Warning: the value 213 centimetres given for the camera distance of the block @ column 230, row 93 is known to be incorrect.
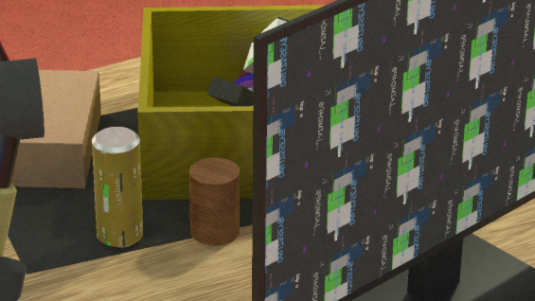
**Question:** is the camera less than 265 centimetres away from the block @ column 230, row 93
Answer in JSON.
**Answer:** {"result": true}

